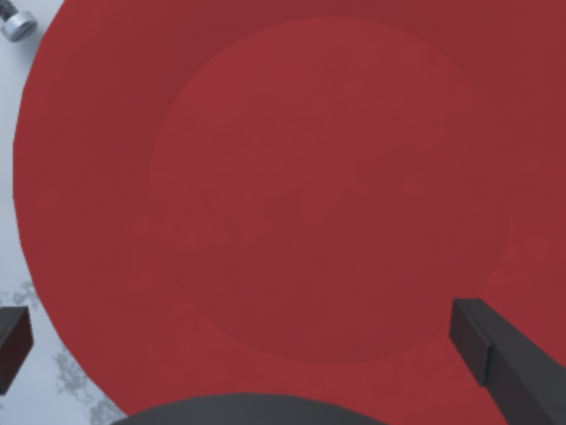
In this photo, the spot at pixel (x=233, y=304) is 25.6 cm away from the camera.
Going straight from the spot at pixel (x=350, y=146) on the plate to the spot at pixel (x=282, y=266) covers 6.2 cm.
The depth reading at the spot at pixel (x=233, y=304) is 25.6 cm.
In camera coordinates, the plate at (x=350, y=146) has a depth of 23.2 cm.
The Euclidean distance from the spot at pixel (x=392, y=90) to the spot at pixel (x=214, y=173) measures 8.3 cm.
